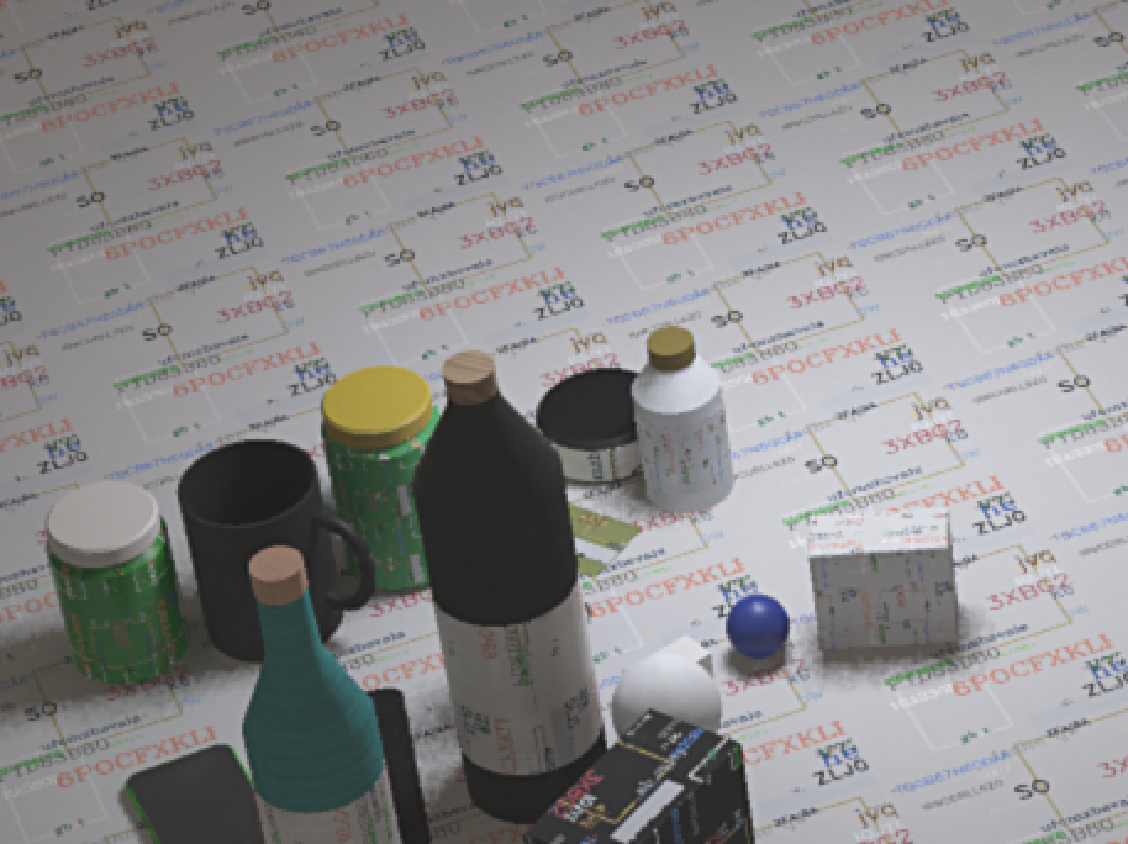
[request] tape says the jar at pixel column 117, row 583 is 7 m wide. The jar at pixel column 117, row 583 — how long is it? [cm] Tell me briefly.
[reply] 12 cm.
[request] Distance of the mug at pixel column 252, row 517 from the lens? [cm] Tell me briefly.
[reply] Looks like 345 cm.
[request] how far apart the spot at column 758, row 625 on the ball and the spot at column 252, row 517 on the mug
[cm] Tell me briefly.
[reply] roughly 34 cm
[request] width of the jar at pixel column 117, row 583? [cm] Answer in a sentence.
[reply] About 7 cm, going by the photo. Is 7 m a typo?
